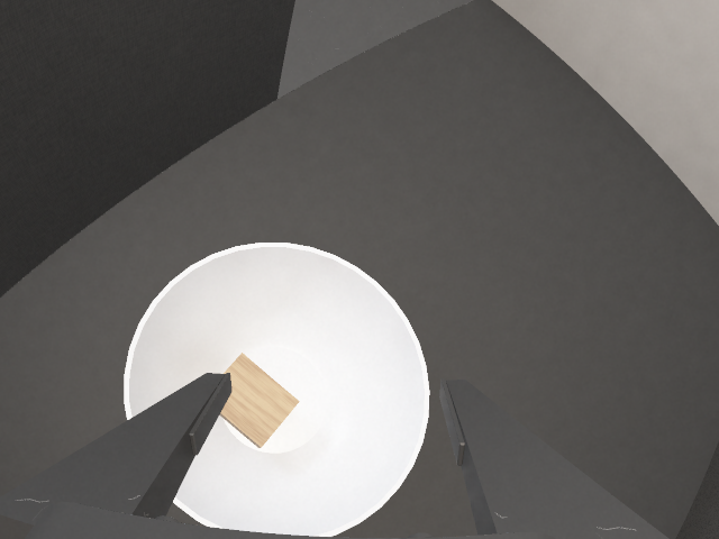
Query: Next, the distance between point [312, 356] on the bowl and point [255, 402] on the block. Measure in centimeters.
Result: 6.4 centimeters.
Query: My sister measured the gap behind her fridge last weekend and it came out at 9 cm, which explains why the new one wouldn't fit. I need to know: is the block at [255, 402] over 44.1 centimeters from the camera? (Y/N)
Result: N.
